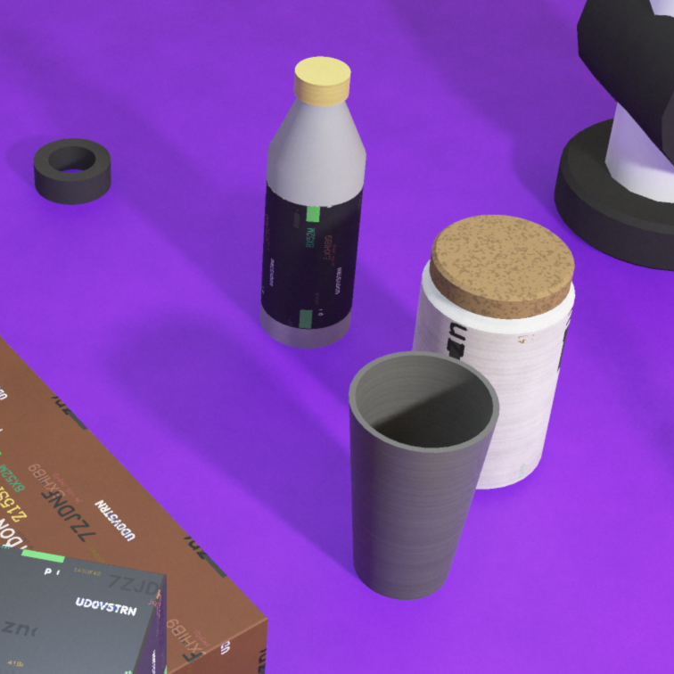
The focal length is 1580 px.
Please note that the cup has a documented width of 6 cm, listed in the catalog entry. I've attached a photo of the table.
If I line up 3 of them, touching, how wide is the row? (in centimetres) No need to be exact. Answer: 18 cm
